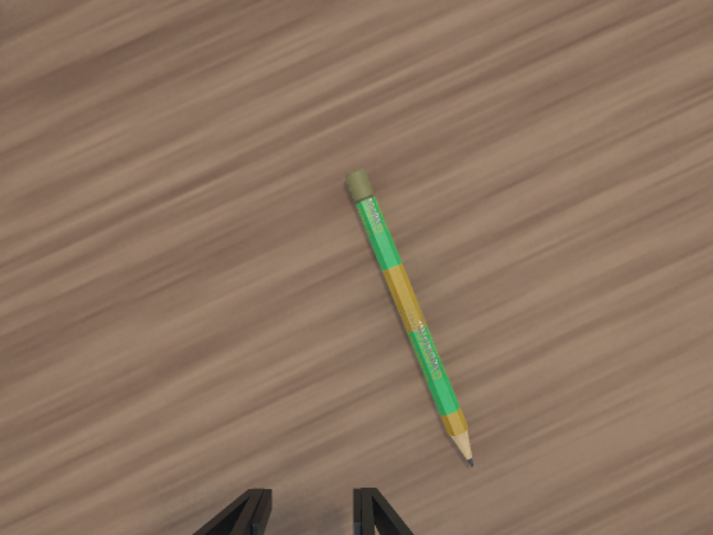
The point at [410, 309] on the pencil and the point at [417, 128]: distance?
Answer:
6.1 cm
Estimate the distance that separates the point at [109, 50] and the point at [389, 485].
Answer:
17.2 cm
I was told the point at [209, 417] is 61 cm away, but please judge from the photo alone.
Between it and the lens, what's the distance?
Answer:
17.3 cm
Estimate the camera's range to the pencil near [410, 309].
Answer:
16.8 cm
